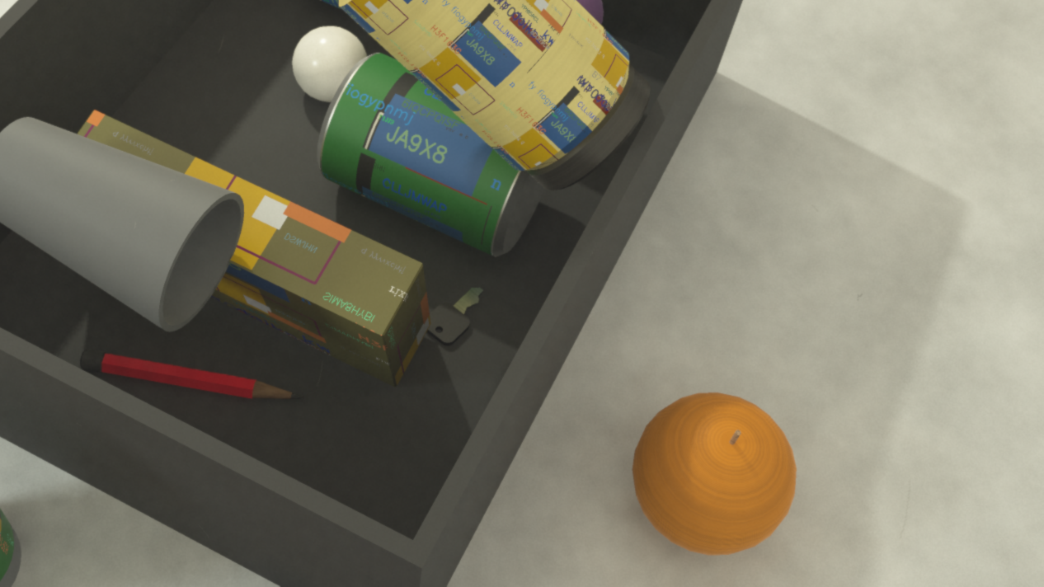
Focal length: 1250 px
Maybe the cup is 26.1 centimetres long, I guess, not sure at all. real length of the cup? 11.3 centimetres
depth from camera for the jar 54.6 centimetres
